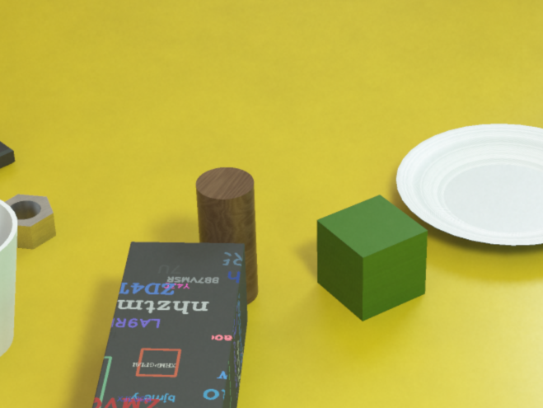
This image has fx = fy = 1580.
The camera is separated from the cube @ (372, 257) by 103 cm.
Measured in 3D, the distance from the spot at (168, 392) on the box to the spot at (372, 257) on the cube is 19 cm.
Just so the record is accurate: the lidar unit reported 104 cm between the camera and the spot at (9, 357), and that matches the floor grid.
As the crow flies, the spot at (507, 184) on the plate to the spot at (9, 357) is 40 cm.
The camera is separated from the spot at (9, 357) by 104 cm.
